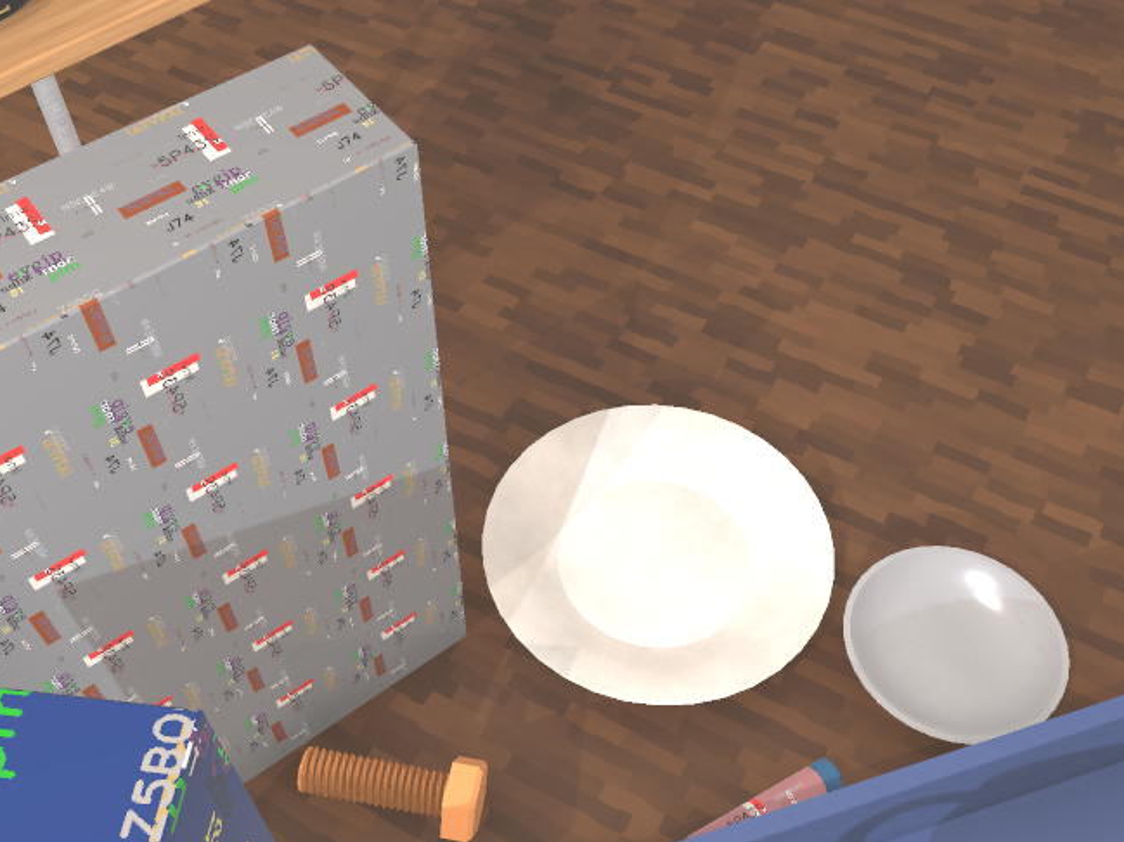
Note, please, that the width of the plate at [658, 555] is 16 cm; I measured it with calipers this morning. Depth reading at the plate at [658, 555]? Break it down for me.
Actual span = 16.0 cm (from the question)
Edges: (484, 555), (833, 555)
Apparent span = 833 - 484 = 349 px
Focal length ≈ 1210 px
Distance = focal length × actual span / apparent span = 1210 × 16.0 / 349 = 55.5 cm
